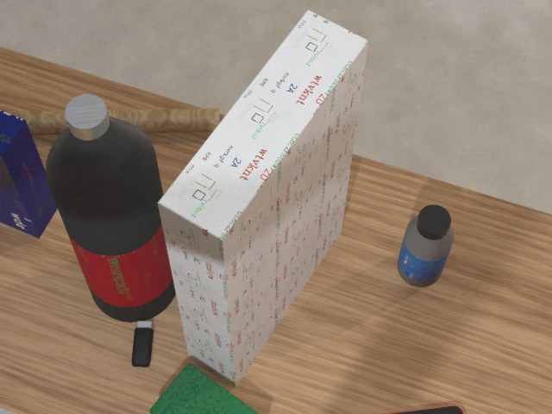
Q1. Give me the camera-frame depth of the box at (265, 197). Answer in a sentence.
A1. It's about 0.738 m away.

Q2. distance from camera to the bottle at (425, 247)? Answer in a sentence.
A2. It's roughly 0.963 m from the lens.

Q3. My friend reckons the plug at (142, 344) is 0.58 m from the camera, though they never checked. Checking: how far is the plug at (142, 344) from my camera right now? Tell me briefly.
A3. 0.995 m, roughly.

